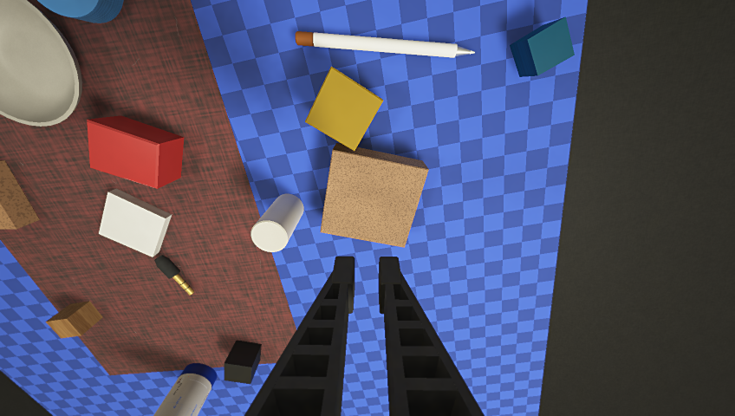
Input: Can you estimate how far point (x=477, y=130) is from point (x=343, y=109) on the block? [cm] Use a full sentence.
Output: The direct distance between point (x=343, y=109) on the block and point (x=477, y=130) works out to 12.5 centimetres.
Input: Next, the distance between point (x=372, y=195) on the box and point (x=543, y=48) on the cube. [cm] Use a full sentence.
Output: The distance from point (x=372, y=195) on the box to point (x=543, y=48) on the cube is 16.4 centimetres.
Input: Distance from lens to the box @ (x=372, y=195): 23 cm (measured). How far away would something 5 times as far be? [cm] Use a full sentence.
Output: Going by the figure you gave, it's 115 centimetres.
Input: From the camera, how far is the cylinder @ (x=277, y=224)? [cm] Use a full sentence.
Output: The range from the camera to the cylinder @ (x=277, y=224) is 21 centimetres.
